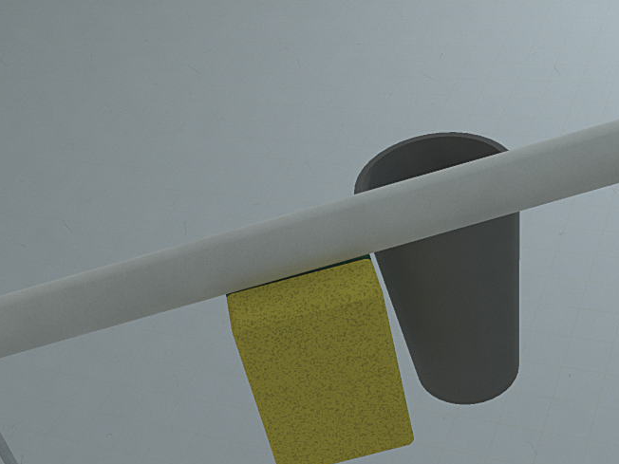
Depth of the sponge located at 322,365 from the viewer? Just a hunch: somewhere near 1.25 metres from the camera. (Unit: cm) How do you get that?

Real size ≈ 5.7 cm
Endpoints: (251, 388), (394, 347)
Size in the image = √((394 - 251)² + (388 - 347)²) = 149 px
Focal length ≈ 1090 px
Depth = focal length × real size / size in the image = 1090 × 5.7 / 149 = 41.7 cm
